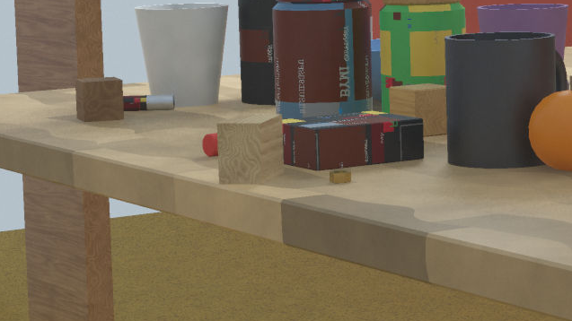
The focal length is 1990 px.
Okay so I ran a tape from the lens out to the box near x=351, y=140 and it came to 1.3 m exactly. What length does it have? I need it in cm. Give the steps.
Distance = 130.0 cm, as given
Edge pixels: (283, 146), (423, 133)
Size in pixels = √((423 - 283)² + (146 - 133)²) = 141 px
Physical size = distance · size in pixels / focal length = 130.0 · 141 / 1990 = 9.2 cm
